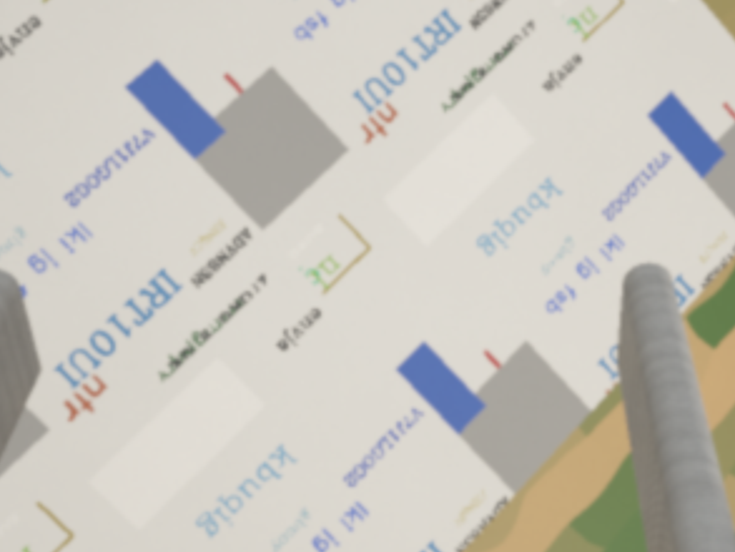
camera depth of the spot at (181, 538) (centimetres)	22.8
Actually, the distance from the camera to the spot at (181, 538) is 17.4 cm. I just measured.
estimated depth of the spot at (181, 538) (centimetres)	17.4
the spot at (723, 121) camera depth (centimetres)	18.7
